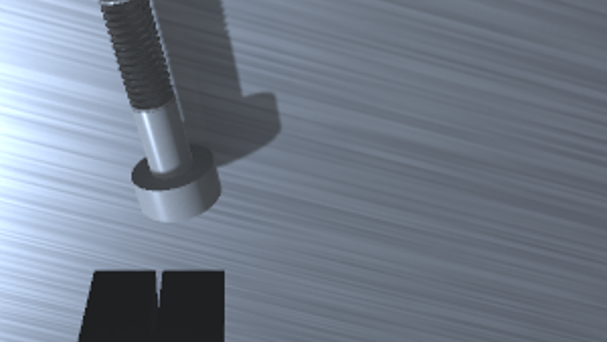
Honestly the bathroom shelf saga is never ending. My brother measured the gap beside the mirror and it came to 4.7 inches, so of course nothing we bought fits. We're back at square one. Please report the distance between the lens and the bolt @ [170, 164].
6.5 inches
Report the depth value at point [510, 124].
7.1 inches
